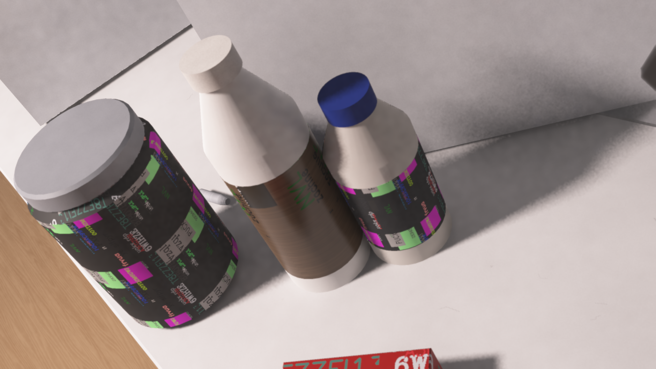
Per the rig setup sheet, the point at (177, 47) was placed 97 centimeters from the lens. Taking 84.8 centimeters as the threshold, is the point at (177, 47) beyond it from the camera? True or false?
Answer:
true
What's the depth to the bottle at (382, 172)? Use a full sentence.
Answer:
The camera is separated from the bottle at (382, 172) by 54.1 centimeters.
